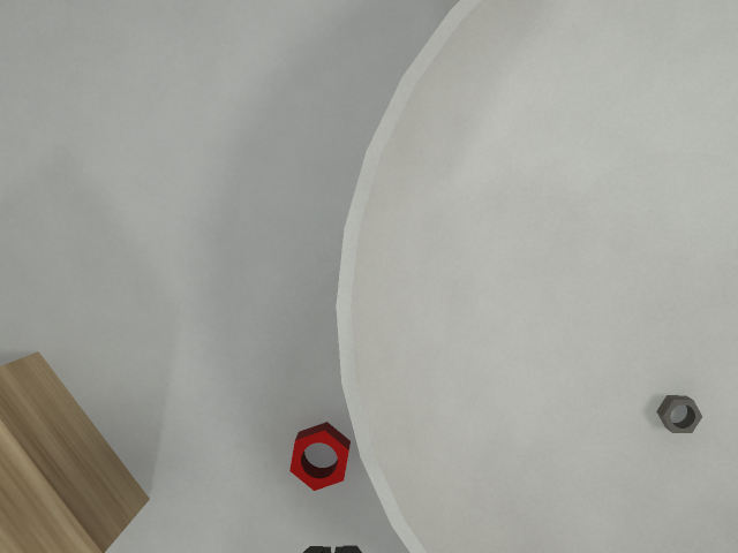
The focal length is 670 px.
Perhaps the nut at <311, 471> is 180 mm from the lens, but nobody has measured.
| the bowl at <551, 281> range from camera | 193 mm |
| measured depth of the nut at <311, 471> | 199 mm |
